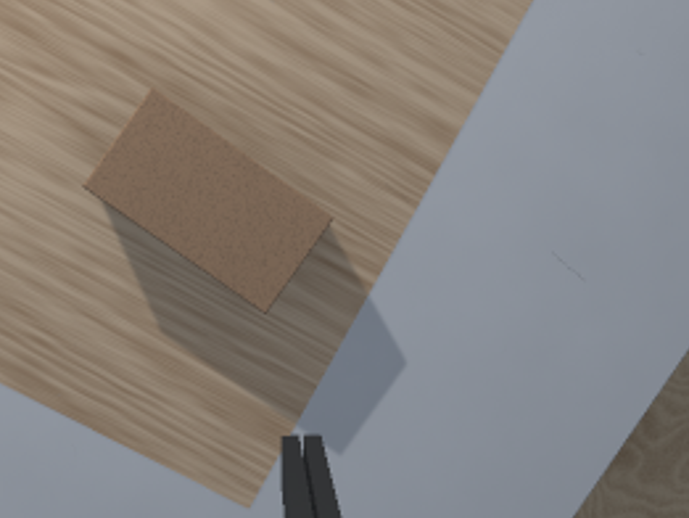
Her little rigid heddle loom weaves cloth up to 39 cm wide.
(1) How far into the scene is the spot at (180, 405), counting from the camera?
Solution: 27.3 cm
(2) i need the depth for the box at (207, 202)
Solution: 24 cm
